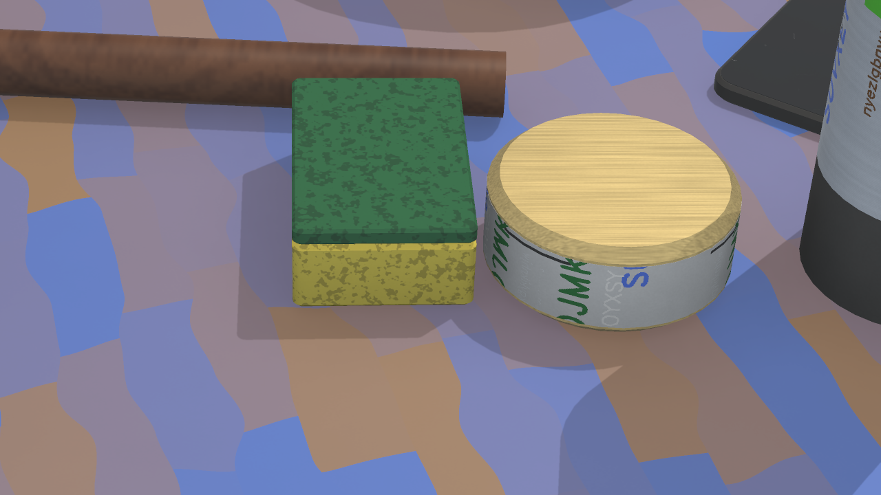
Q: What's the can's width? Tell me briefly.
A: Maybe 8.3cm.
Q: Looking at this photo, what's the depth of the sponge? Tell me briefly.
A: Roughly 62.7cm.
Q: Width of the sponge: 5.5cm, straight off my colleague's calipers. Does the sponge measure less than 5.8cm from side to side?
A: yes
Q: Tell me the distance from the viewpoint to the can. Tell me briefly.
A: Depth: 57.1cm.
